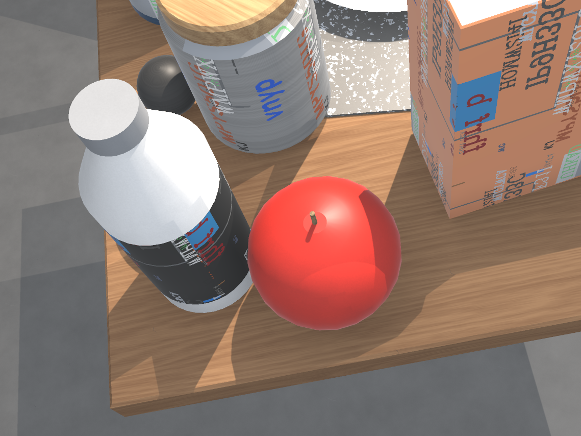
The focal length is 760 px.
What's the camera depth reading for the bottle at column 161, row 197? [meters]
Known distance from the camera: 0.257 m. 0.257 m.
